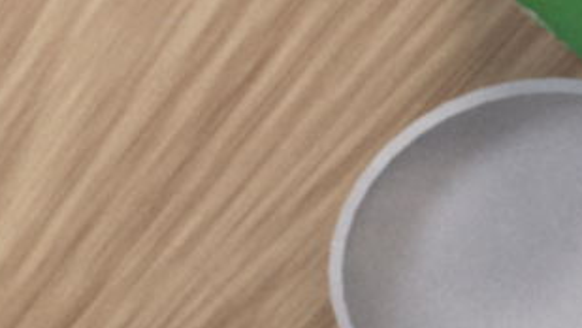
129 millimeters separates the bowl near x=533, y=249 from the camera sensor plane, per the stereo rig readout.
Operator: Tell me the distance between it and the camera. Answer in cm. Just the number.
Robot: 12.9
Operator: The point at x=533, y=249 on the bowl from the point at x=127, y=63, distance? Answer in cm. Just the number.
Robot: 8.6
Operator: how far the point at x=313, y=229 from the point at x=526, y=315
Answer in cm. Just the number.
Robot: 4.8
